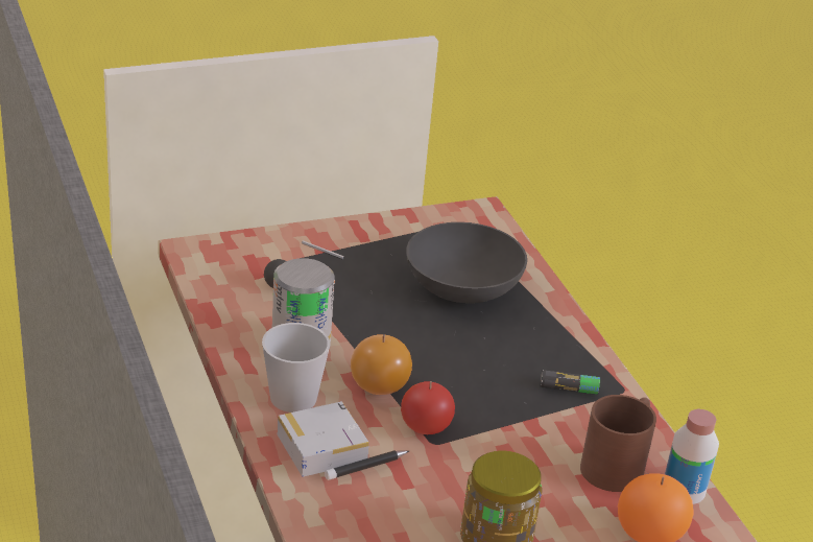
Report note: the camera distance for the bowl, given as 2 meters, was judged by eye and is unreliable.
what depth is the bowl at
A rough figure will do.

2.1 meters

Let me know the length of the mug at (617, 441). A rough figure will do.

0.1 meters

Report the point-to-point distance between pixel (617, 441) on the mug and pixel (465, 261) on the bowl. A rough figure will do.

0.5 meters

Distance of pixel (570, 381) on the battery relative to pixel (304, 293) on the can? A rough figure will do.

0.3 meters

